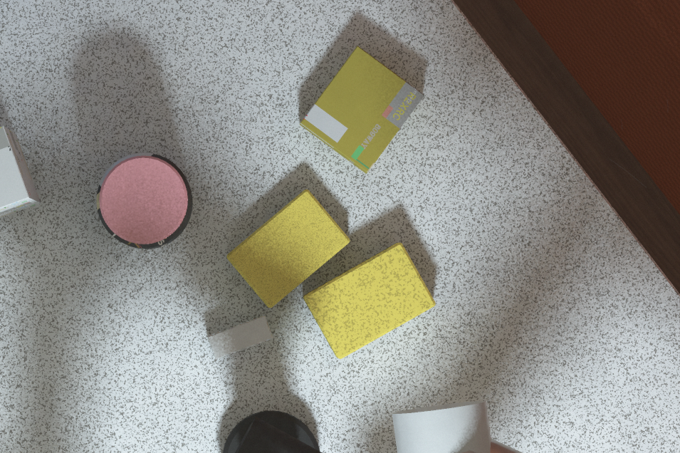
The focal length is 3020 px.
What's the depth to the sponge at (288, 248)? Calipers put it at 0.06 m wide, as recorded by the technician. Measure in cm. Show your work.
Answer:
Physical span ≈ 6.0 cm (your figure)
Opposite edges: (266, 222), (310, 275)
Span in the image = √((310 - 266)² + (275 - 222)²) = 69 px
Depth = focal length · physical span / span in the image = 3020 · 6.0 / 69 = 262.6 cm
